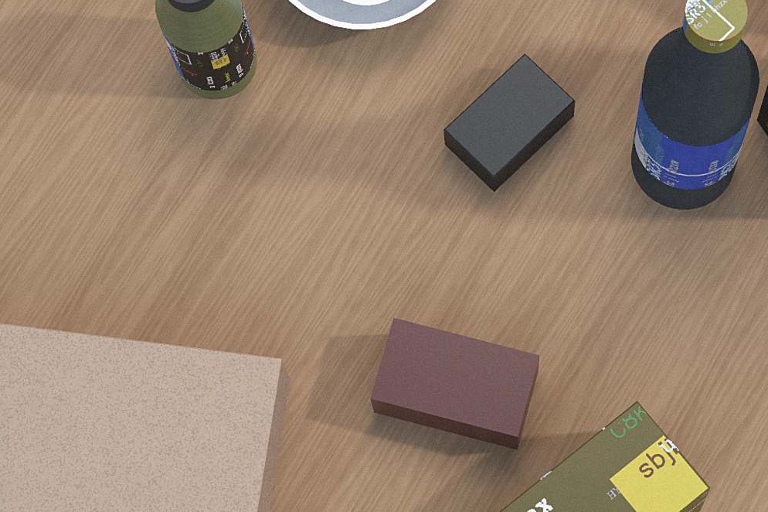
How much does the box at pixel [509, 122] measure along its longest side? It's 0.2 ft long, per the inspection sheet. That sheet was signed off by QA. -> 0.2 ft
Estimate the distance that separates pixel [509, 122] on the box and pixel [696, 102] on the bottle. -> 0.5 ft
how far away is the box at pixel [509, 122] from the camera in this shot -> 3.9 ft
